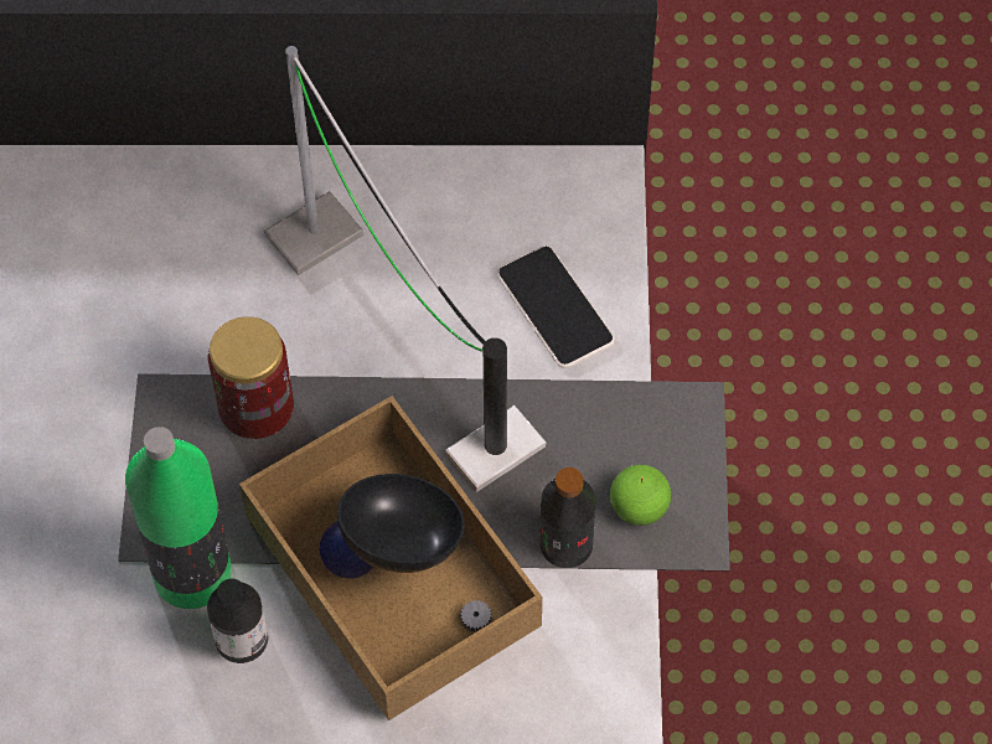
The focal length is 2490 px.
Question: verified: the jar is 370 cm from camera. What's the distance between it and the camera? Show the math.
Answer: Distance from the camera = 370.0 cm, as given
So the depth is 370.0 cm.
